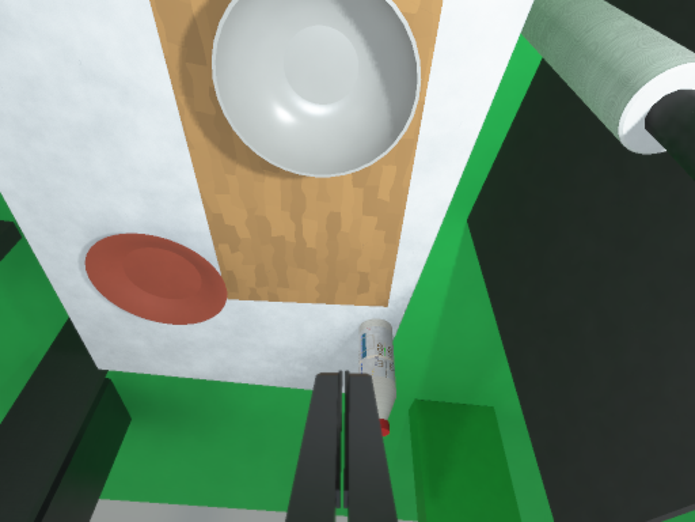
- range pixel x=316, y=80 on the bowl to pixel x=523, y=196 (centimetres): 76
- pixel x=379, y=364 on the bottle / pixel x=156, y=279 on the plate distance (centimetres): 35
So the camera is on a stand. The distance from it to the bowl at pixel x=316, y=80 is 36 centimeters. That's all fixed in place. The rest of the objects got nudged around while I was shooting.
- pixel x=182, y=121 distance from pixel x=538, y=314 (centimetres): 73
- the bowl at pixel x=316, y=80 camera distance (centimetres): 36
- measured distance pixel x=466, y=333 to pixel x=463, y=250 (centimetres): 49
